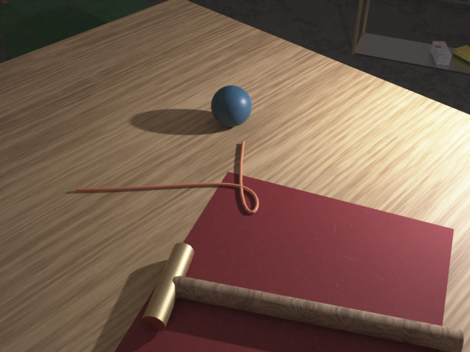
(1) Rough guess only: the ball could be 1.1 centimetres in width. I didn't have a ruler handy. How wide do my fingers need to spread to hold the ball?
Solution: Around 6.4 centimetres.
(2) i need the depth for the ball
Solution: Around 86.2 centimetres.
